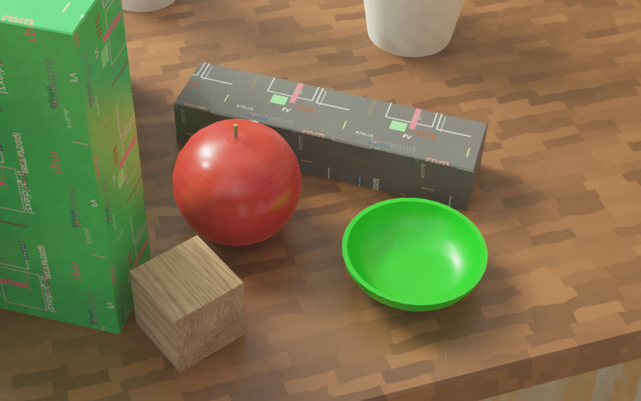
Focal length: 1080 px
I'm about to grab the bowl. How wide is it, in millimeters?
around 88 mm
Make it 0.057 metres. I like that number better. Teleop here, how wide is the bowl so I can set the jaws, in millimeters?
around 88 mm
